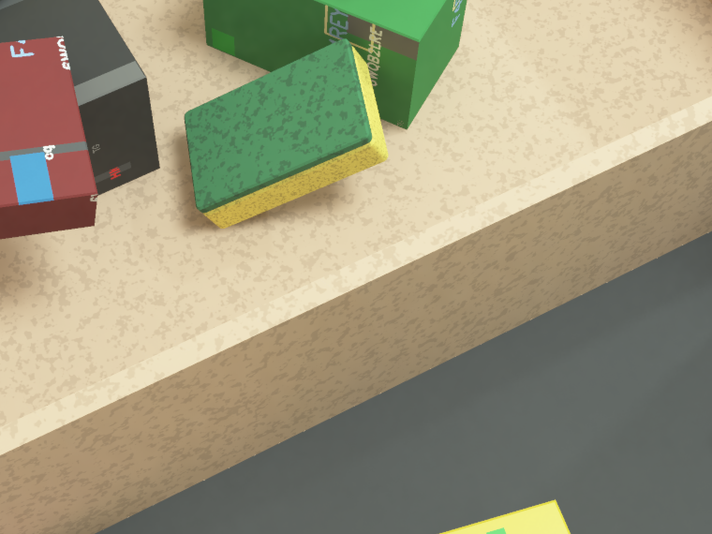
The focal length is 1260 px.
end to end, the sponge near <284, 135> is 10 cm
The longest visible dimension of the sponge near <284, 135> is 10 cm.
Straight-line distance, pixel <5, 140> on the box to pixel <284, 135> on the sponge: 14.5 cm.
